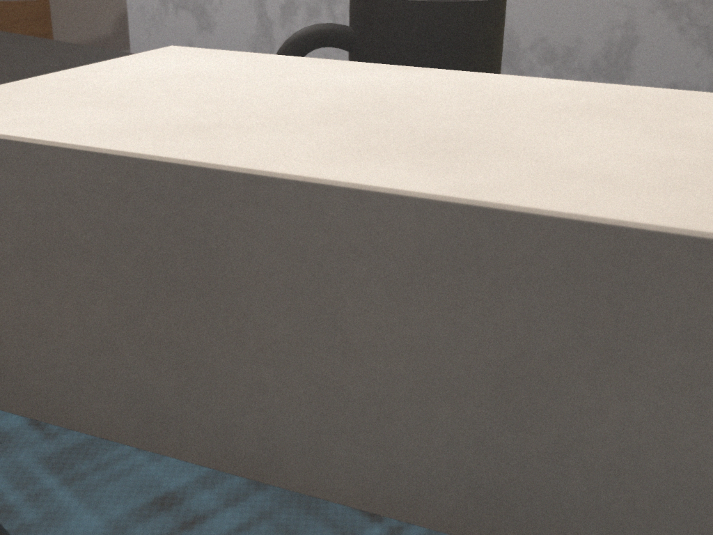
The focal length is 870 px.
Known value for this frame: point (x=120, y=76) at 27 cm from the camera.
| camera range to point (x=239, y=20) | 99.2 cm |
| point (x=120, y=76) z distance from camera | 27 cm |
